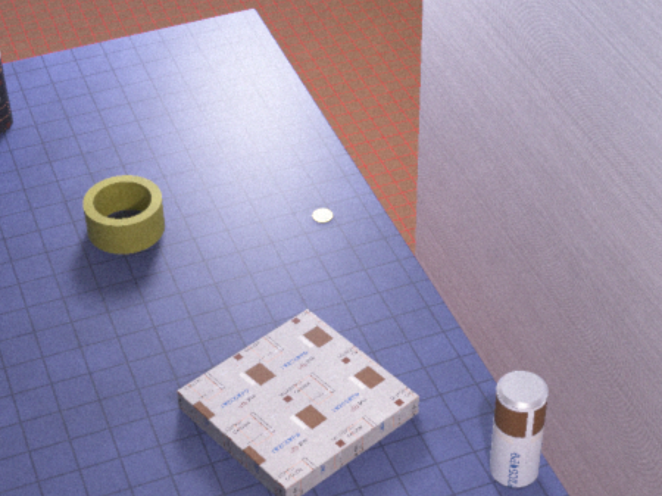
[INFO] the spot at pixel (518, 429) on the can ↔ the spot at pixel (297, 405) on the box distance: 0.26 m
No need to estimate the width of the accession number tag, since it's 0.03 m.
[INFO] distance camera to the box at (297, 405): 1.62 m
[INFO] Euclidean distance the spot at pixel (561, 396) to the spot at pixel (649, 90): 0.67 m
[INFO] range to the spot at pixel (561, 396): 2.29 m
